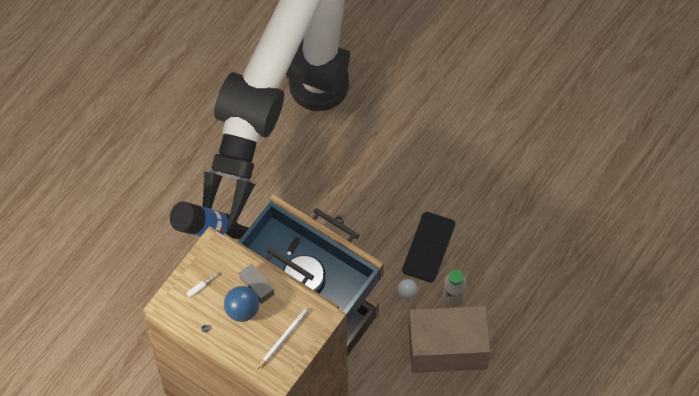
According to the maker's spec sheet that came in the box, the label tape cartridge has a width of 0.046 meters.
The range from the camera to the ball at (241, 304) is 3.67 meters.
